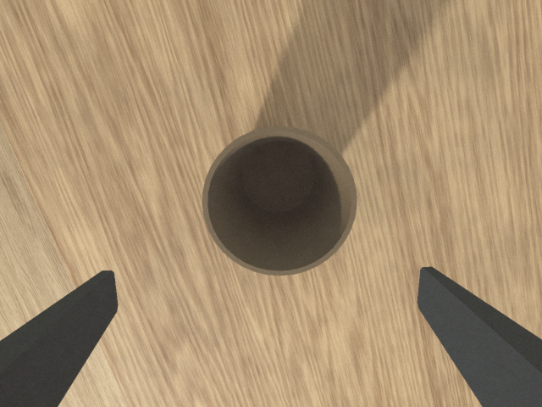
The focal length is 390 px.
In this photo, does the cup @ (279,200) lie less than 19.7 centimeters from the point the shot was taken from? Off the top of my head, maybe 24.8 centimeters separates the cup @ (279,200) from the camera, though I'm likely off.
No.

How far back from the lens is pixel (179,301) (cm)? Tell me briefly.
Roughly 31.7 centimeters from the viewpoint.

